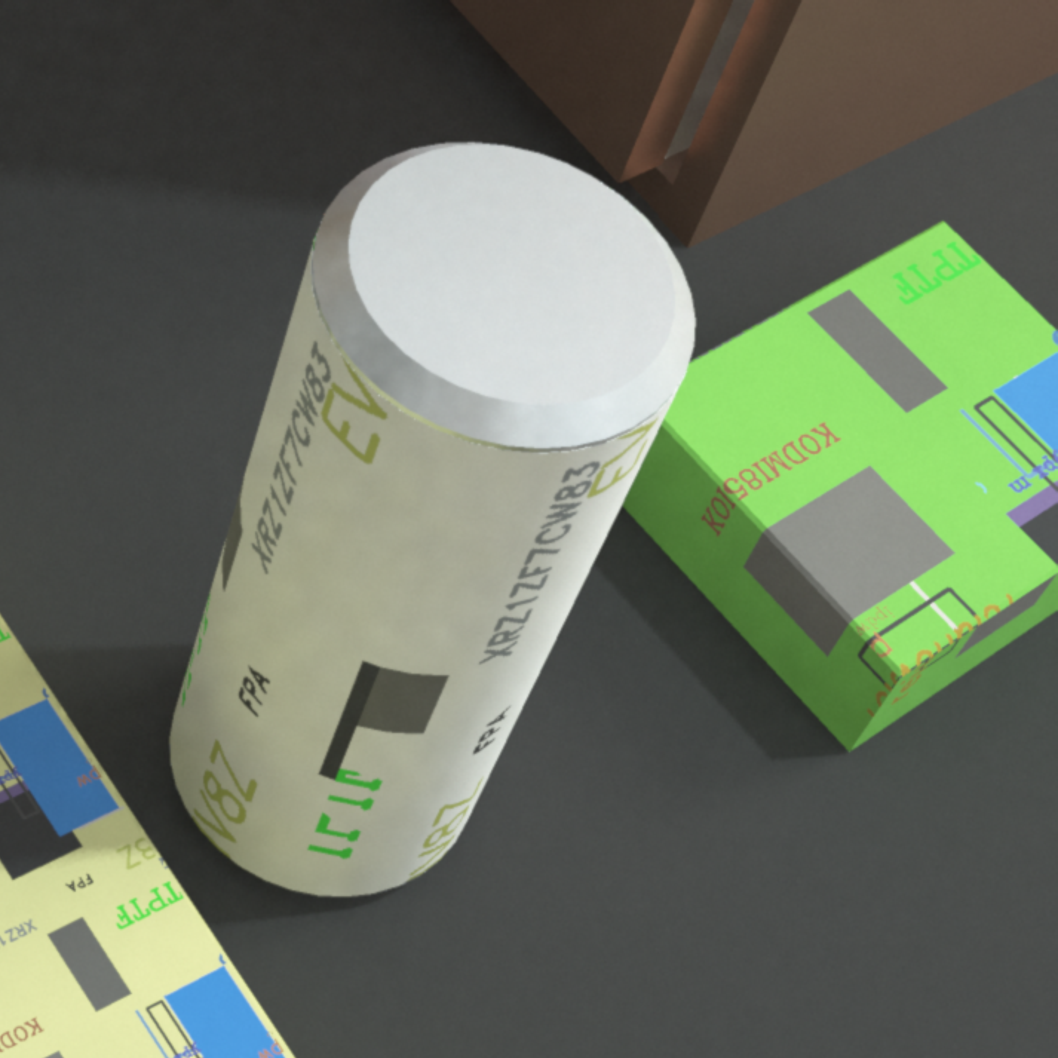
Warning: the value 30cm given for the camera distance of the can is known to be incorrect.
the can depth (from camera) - 36.8cm
